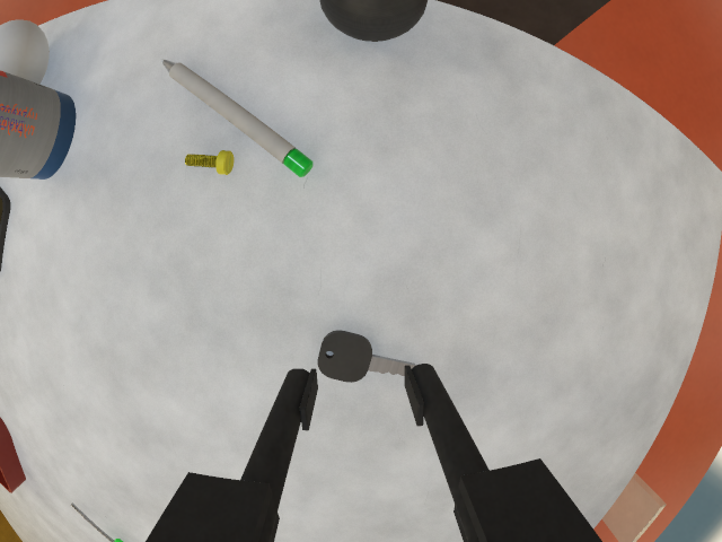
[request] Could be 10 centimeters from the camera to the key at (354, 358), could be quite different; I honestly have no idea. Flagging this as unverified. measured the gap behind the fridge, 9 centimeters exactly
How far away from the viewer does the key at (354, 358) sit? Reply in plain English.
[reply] The key at (354, 358) sits 15 centimeters from the camera.
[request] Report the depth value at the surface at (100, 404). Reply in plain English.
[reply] The depth at the surface at (100, 404) is 16 centimeters.
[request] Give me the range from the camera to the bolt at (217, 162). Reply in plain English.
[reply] The bolt at (217, 162) has a depth from the camera of 13 centimeters.
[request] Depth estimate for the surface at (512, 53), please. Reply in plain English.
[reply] Measured from the camera, the surface at (512, 53) is 13 centimeters away.
